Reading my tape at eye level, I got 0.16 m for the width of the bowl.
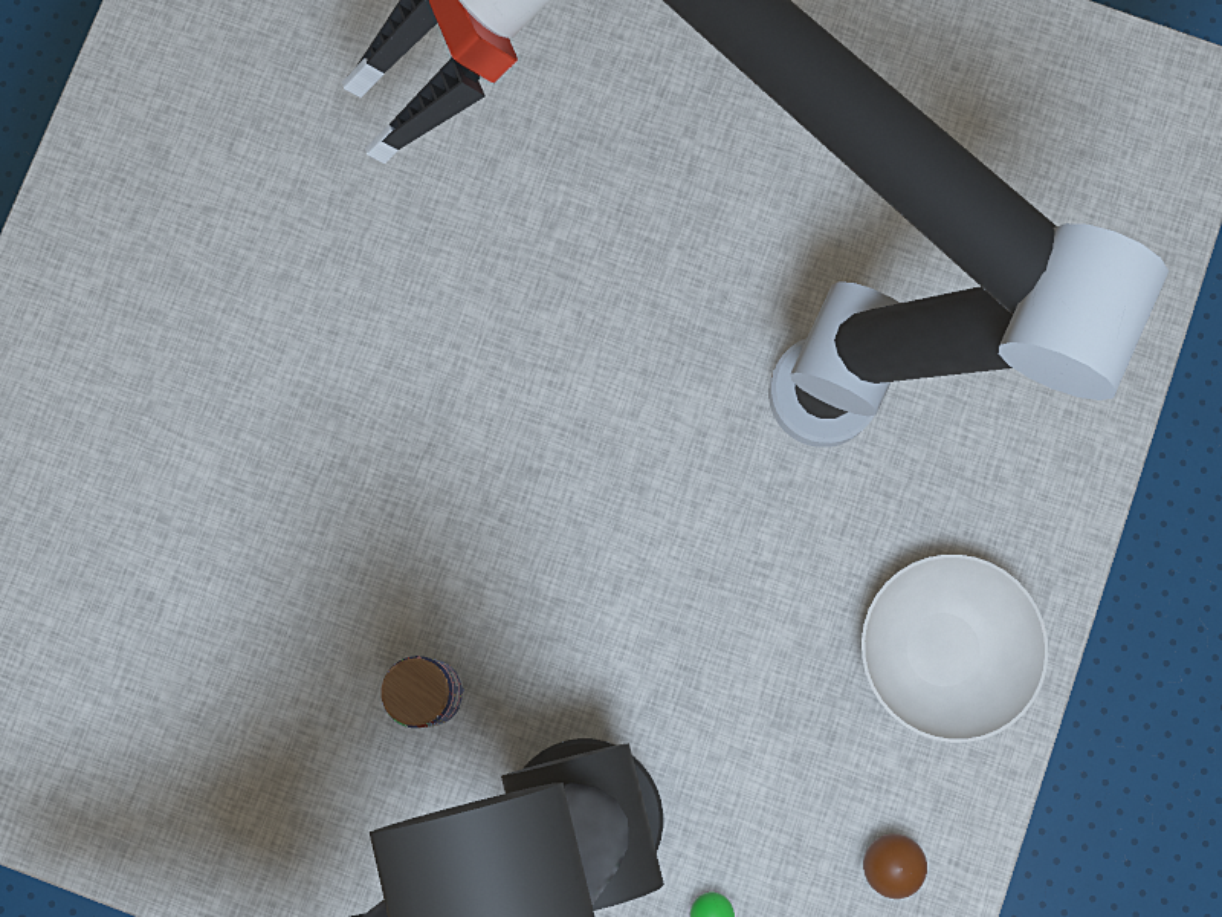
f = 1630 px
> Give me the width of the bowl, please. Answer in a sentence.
That's given as 0.16 m.
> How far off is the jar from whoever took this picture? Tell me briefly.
1.33 m from the camera.
